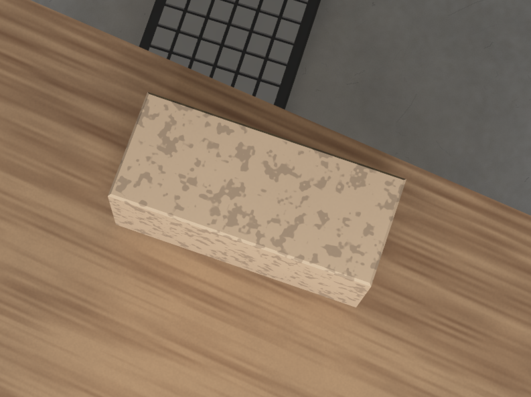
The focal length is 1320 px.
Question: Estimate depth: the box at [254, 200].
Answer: 40 cm or so.

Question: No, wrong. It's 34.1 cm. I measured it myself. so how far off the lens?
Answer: No need to estimate: it's 34.1 cm.

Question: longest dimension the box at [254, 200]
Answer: It's 7.2 cm long.

